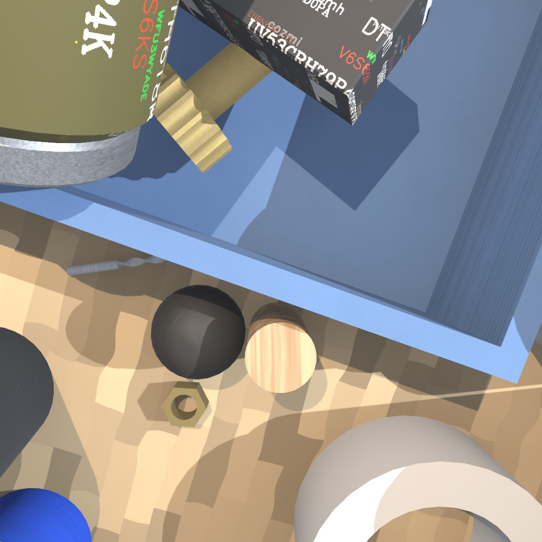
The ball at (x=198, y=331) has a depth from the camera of 184 millimeters.
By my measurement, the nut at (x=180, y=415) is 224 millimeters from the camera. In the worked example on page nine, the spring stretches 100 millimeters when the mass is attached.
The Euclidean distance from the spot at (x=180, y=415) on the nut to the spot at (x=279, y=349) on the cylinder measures 83 millimeters.
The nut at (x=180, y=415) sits 224 millimeters from the camera.
